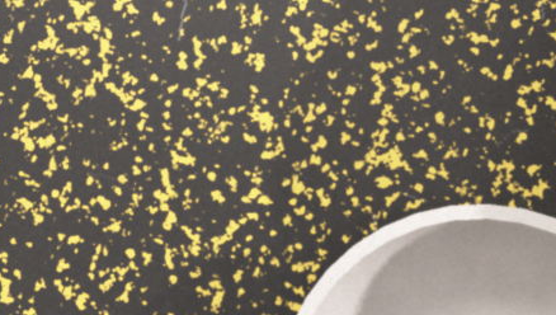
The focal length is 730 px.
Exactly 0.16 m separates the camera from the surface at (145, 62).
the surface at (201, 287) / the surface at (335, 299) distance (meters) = 0.032
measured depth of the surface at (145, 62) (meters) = 0.16
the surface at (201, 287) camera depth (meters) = 0.157
